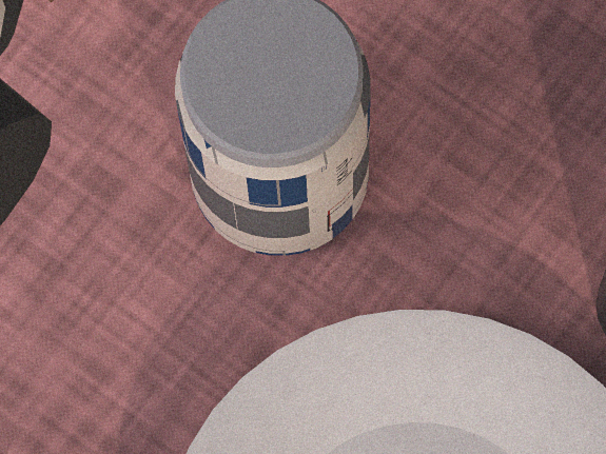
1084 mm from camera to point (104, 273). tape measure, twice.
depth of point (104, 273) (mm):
1084
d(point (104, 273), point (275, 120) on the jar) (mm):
147
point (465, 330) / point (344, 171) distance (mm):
94
